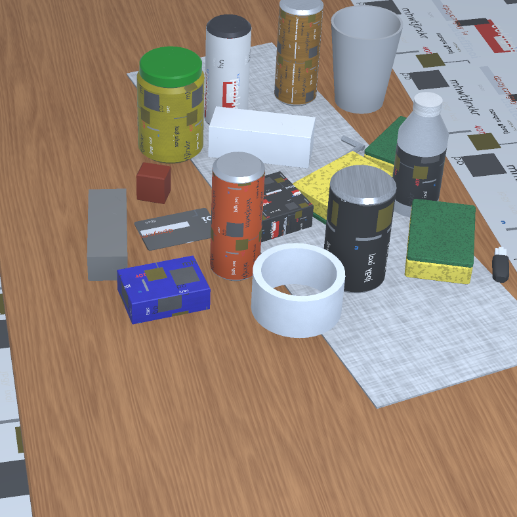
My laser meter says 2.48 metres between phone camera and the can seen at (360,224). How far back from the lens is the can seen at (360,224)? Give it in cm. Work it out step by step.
Depth ≈ 248.0 cm (from the question)
So the depth is 248.0 cm.
